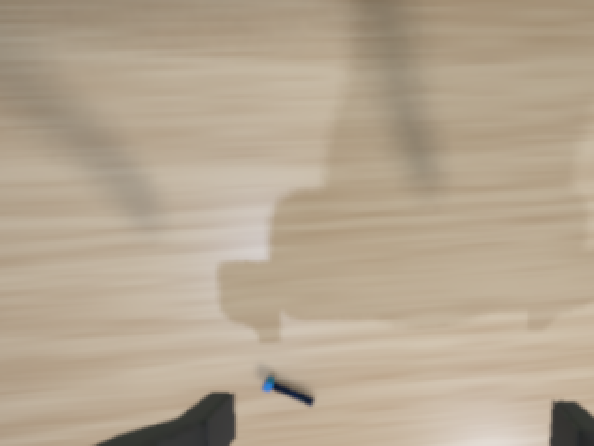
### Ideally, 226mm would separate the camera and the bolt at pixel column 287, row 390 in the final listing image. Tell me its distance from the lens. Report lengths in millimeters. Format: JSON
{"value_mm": 188}

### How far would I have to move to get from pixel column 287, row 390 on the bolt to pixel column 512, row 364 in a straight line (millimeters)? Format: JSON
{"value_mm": 98}

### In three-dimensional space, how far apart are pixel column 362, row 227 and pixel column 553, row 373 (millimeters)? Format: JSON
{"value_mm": 109}

